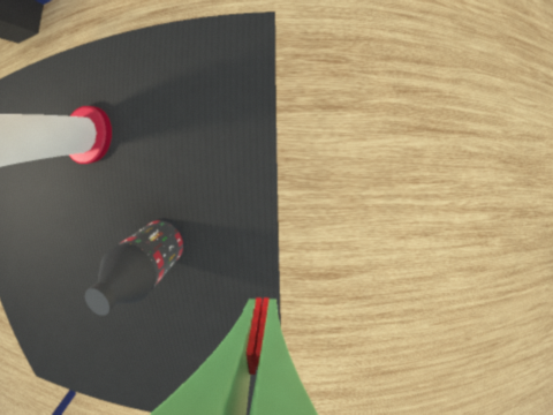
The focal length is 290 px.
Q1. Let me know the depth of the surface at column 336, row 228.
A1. It's 122.3 cm away.

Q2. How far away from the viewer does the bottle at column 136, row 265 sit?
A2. Close to 27.4 cm.

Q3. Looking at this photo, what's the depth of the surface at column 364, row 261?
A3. The surface at column 364, row 261 sits about 125.5 cm away.

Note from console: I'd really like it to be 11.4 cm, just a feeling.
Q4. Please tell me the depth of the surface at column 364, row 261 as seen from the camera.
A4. Roughly 125.5 cm.

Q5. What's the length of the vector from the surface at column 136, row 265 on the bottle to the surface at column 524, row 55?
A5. They're about 188.8 cm apart.

